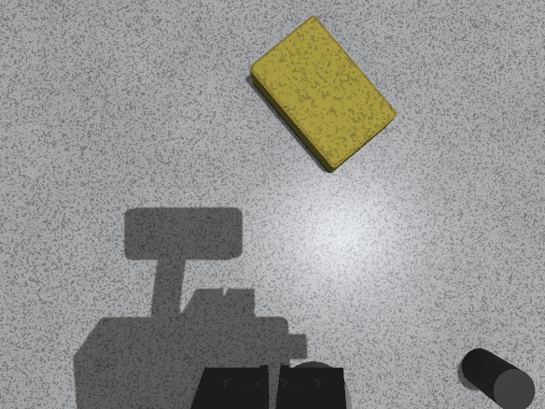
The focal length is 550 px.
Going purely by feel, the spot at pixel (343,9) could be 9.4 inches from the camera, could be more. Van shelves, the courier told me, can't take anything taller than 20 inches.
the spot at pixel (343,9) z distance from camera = 15.5 inches
